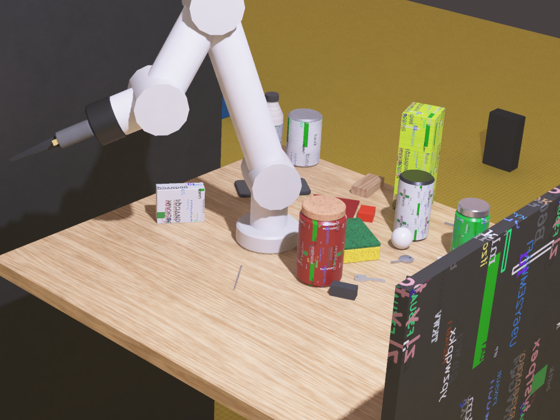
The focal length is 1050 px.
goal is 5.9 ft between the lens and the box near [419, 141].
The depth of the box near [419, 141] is 6.6 ft.
